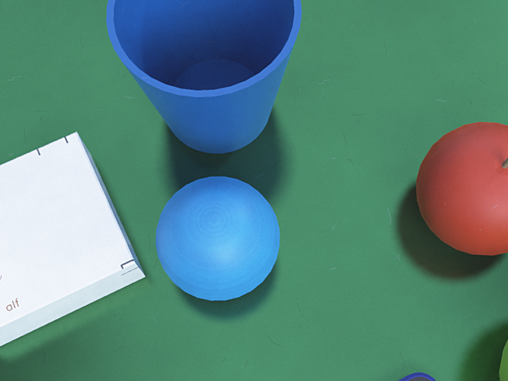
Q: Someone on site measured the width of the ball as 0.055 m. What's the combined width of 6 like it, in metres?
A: 0.33 m
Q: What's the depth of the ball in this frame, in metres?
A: Approx. 0.288 m
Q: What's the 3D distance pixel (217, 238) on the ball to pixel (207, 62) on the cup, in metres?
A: Approx. 0.127 m
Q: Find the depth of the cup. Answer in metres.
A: Approx. 0.376 m
